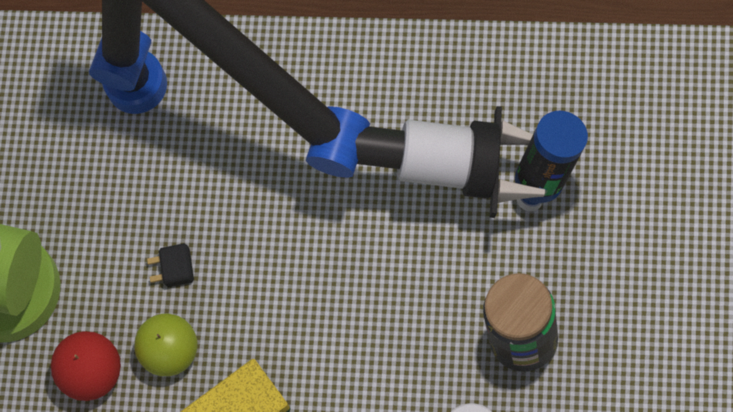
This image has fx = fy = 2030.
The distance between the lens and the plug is 7.5 ft.
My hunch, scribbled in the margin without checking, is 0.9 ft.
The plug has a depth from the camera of 7.5 ft.
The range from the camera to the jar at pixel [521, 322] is 6.9 ft.
